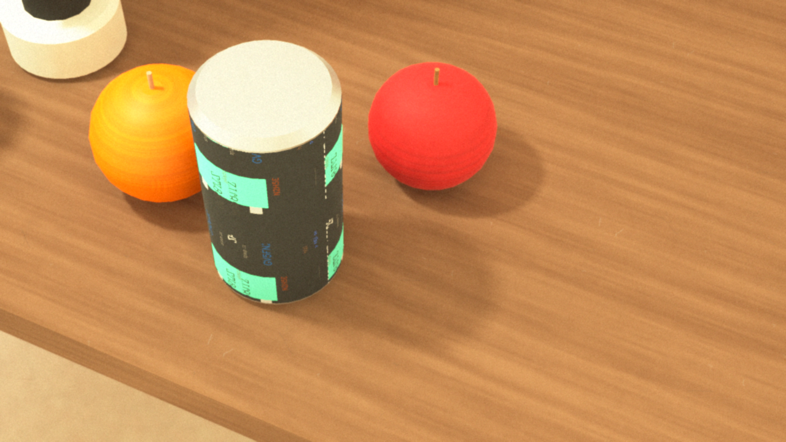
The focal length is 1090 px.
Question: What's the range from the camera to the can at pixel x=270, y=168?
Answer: 45.7 cm

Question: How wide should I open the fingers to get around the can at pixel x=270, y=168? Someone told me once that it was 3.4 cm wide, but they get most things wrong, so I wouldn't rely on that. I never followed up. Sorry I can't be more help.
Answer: 6.3 cm

